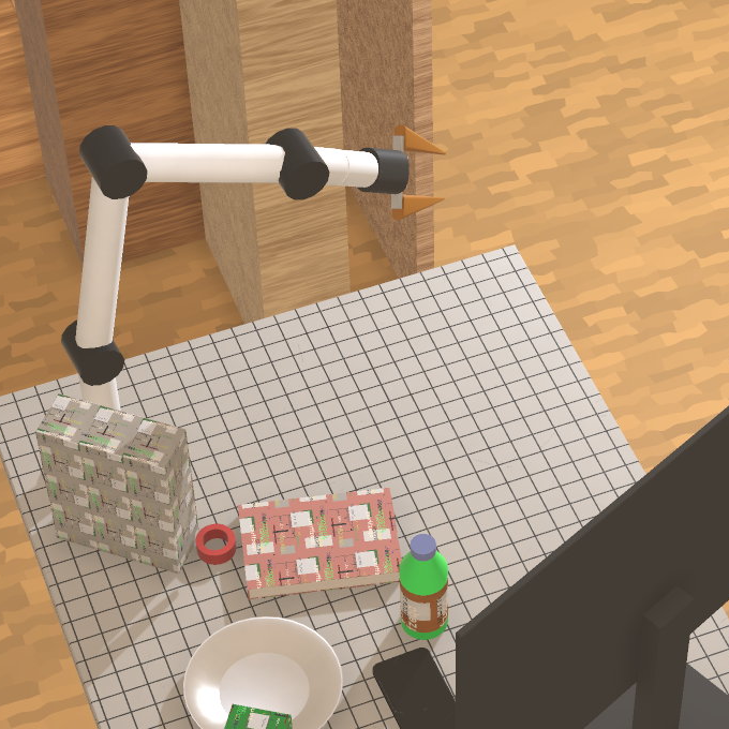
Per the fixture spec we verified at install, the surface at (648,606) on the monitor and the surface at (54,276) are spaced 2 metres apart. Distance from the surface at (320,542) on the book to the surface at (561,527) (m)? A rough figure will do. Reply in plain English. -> I get 0.3 metres.
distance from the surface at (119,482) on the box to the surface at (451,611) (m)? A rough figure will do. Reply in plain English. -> 0.4 metres
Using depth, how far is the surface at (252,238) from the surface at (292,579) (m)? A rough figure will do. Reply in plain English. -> Straight line: 1.2 metres.
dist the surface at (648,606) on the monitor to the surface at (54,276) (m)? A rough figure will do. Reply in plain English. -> It's 2 metres, as stated.
